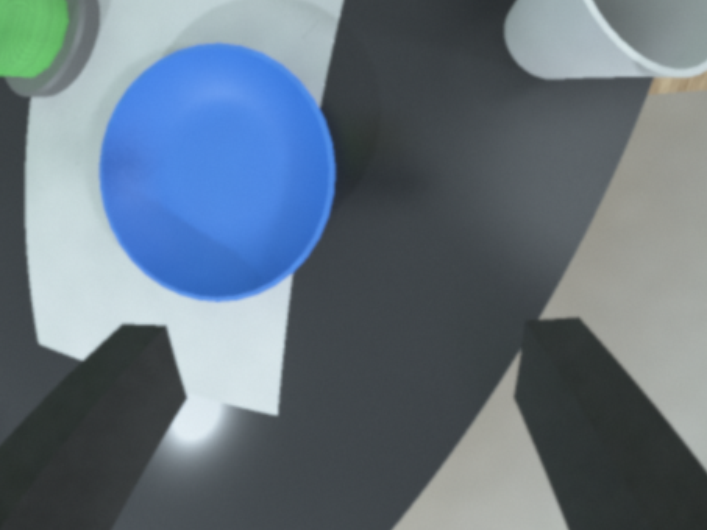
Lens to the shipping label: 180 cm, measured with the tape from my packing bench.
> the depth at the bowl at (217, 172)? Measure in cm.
23.2
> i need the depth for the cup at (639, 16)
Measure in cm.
14.1
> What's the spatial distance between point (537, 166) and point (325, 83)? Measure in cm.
13.3
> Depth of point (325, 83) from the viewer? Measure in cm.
21.7
